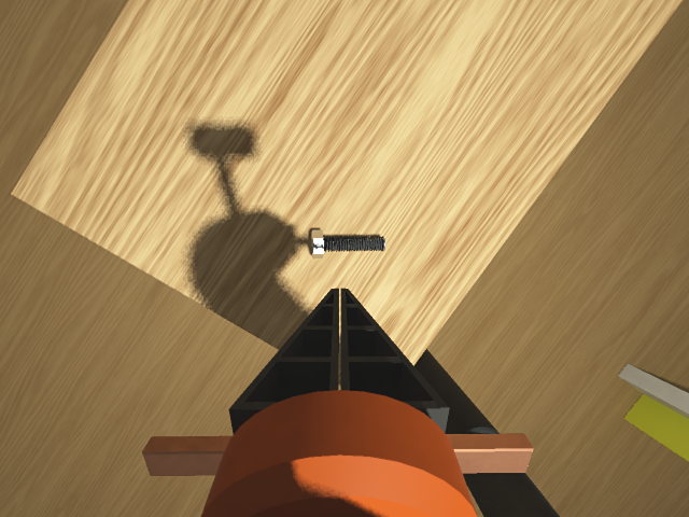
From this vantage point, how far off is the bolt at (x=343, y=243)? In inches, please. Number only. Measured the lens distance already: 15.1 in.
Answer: 15.1
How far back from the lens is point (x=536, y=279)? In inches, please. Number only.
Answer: 59.1
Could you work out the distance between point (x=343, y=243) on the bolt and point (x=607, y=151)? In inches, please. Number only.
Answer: 66.3
